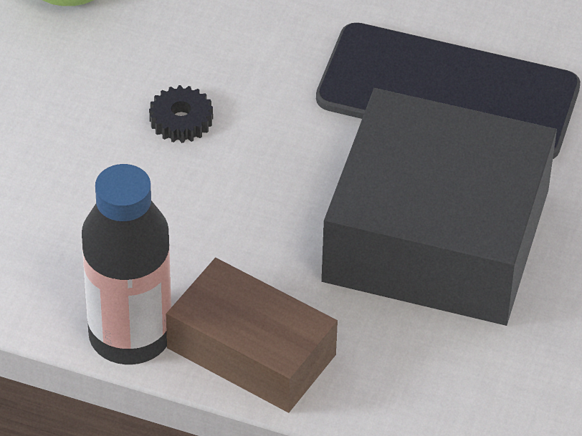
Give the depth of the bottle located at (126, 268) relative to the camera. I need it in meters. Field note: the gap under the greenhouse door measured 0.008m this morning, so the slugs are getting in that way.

About 1.45m.

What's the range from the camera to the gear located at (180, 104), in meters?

About 1.64m.

